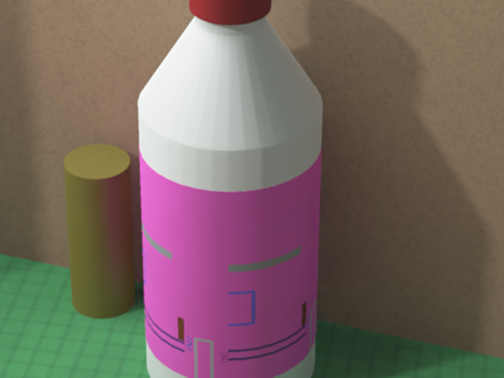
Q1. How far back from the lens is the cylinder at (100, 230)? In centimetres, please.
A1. Measured from the camera, the cylinder at (100, 230) is 74.5 cm away.

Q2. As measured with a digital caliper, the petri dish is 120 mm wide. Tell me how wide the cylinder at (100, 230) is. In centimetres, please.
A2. Edge to edge, the cylinder at (100, 230) spans 2.7 cm.

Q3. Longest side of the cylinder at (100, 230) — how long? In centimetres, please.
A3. The longest visible dimension of the cylinder at (100, 230) is 7.5 cm.

